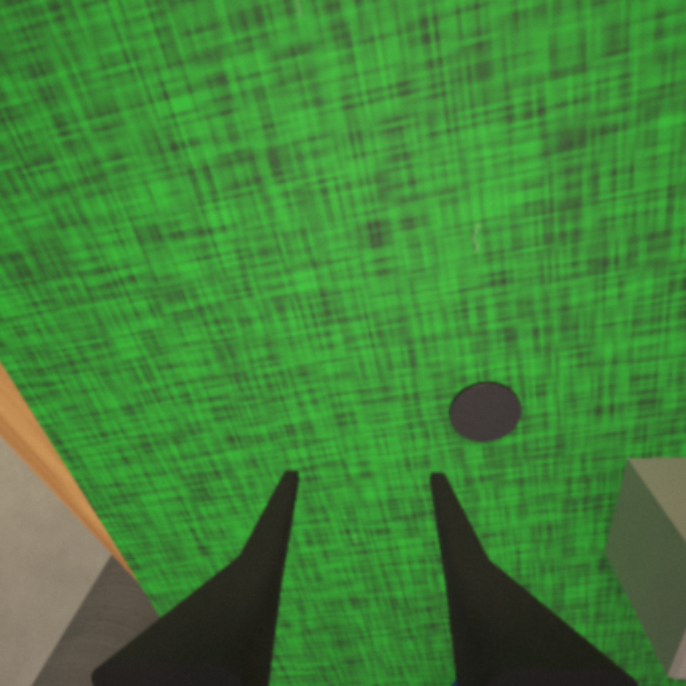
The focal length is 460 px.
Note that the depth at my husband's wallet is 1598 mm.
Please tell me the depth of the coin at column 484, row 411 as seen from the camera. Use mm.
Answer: ~144 mm
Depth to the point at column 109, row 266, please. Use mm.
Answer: ~134 mm
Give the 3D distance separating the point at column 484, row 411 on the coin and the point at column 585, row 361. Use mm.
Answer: ~34 mm
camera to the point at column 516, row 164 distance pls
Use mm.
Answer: ~112 mm
